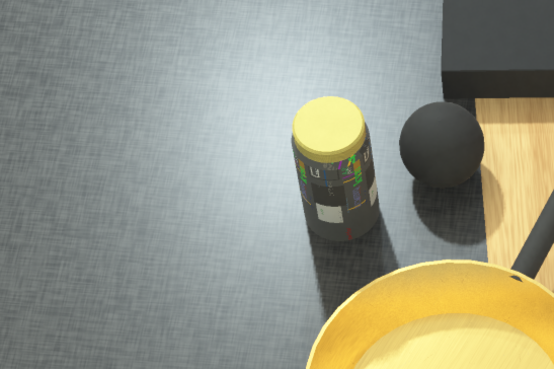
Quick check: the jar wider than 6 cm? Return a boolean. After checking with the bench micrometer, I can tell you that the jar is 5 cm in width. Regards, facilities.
false
